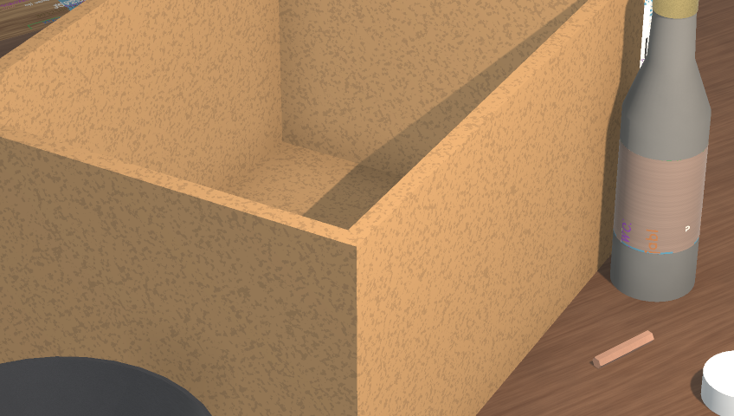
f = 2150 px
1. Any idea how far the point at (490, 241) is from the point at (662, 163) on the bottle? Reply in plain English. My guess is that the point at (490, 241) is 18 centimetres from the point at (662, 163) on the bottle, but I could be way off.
Roughly 17 centimetres in a straight line.
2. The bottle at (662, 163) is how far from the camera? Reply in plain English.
Somewhere near 144 centimetres.
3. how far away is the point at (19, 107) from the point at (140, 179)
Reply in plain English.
It comes to 17 centimetres.
